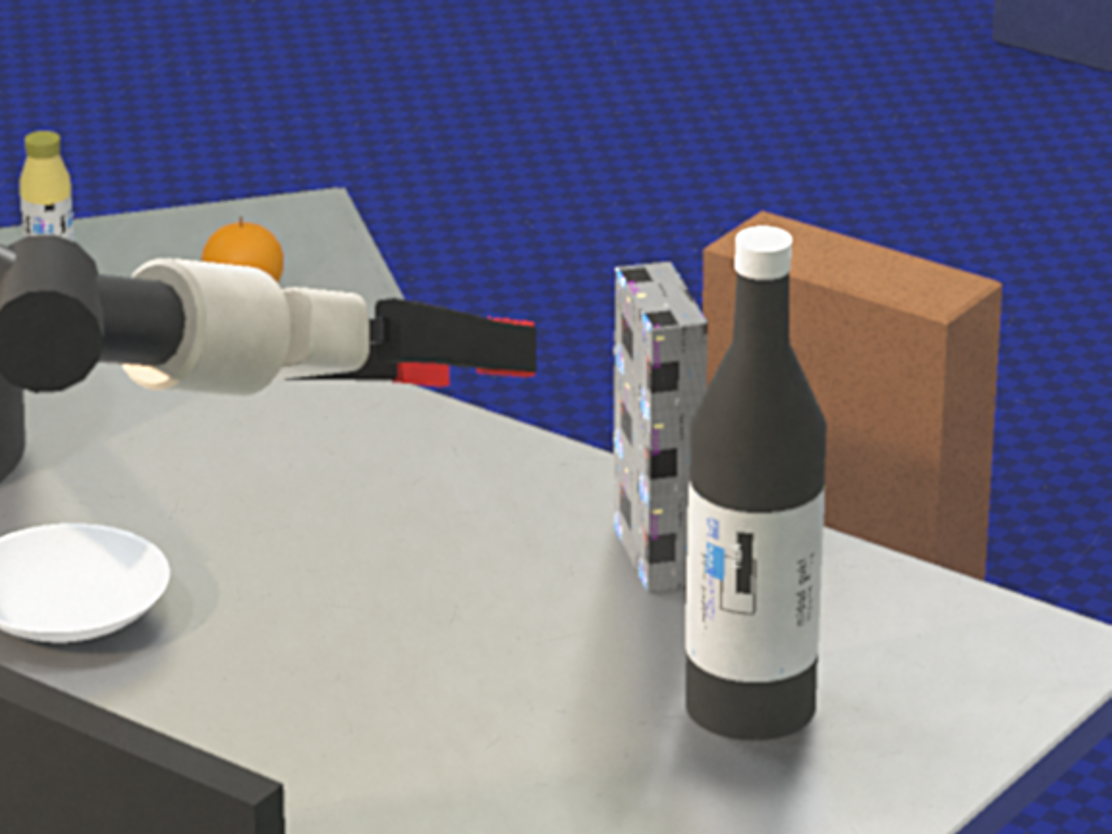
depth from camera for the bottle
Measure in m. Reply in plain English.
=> I'd estimate 2.35 m.
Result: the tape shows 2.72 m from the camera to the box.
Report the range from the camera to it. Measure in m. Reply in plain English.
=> 2.72 m from the camera.
